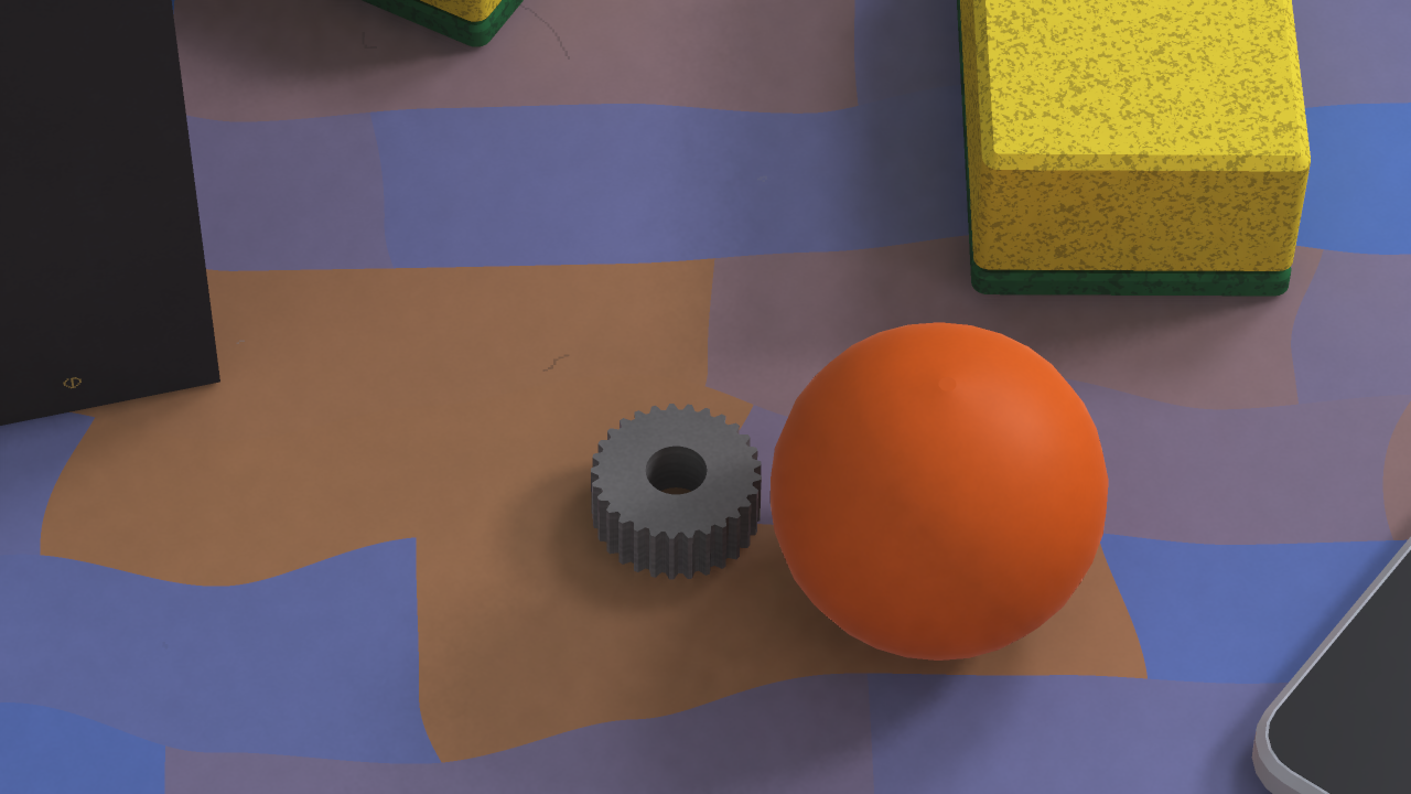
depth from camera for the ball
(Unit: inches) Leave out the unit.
27
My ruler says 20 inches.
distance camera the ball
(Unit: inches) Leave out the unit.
20
